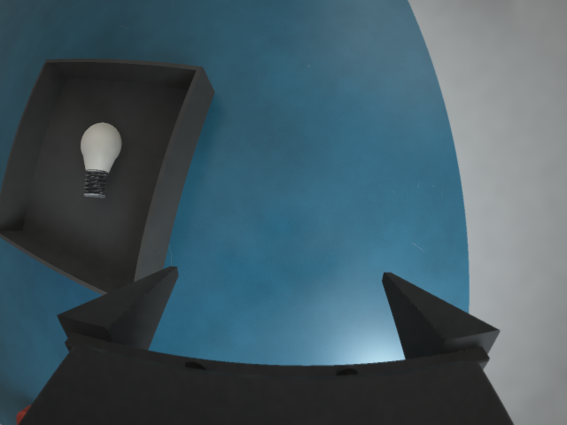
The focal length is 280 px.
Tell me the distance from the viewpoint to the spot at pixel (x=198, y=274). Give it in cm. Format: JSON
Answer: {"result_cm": 17.6}
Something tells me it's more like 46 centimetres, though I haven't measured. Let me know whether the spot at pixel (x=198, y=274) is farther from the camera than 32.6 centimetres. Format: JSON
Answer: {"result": false}
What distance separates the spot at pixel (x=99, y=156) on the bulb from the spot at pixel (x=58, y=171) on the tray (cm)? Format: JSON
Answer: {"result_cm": 6.8}
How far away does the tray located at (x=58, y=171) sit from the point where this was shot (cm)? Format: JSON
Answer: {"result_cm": 17.6}
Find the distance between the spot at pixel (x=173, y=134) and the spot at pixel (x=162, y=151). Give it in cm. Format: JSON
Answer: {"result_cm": 3.8}
